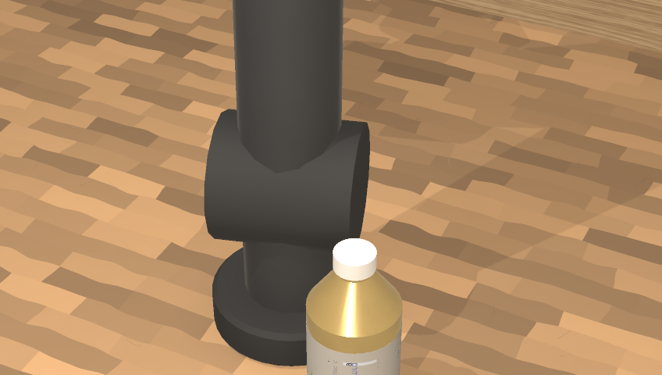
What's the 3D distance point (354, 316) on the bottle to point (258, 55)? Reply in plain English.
It's about 19 cm.
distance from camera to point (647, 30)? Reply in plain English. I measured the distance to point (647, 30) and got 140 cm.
140 cm, as you mentioned.
